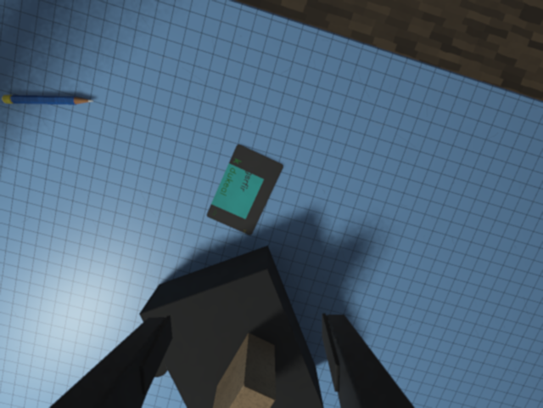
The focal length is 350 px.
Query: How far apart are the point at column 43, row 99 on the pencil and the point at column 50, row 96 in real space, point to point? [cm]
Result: 0.7 centimetres
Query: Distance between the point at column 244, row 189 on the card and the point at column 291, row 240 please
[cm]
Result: 7.7 centimetres
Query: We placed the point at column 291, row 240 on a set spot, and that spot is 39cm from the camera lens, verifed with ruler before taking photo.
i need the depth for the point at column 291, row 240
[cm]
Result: 39 centimetres
